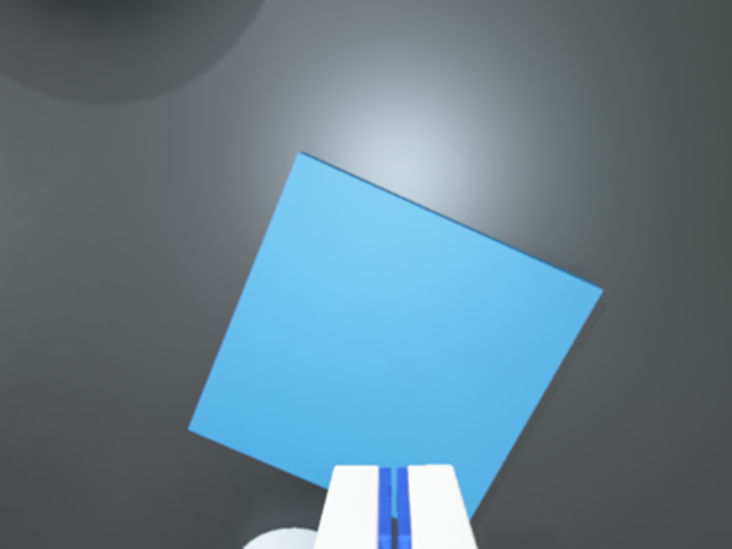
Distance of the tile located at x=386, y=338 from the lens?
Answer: 170 mm
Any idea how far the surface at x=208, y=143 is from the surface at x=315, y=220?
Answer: 41 mm
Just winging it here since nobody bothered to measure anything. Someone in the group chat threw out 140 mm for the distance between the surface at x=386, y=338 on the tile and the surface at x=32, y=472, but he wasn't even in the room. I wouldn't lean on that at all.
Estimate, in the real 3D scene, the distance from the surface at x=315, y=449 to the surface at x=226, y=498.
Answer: 44 mm
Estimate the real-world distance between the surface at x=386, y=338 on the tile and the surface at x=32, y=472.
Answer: 141 mm
